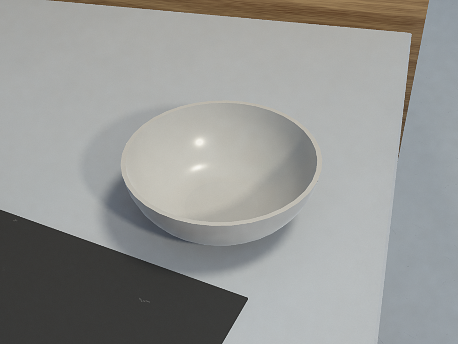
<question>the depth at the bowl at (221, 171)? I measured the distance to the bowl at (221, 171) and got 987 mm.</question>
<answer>987 mm.</answer>
